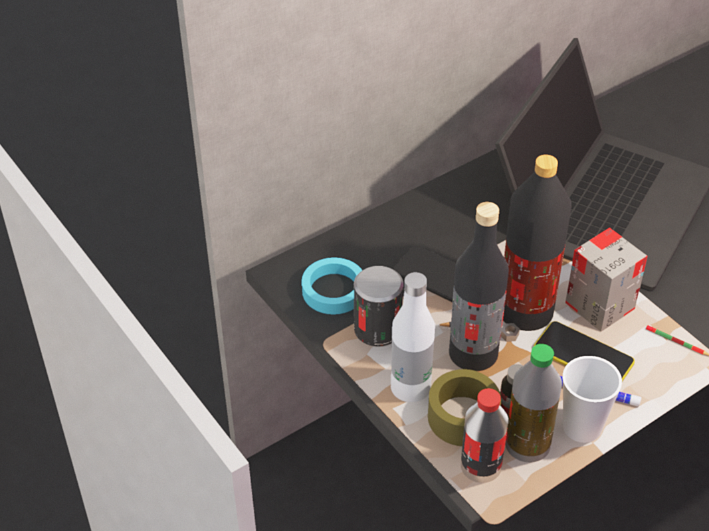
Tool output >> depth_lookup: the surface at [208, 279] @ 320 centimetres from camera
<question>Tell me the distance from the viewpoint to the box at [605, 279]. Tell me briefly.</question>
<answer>207 centimetres.</answer>
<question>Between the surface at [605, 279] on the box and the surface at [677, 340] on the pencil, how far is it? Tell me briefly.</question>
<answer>Straight line: 18 centimetres.</answer>
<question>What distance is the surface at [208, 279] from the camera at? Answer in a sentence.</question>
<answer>The camera is 320 centimetres from the surface at [208, 279].</answer>
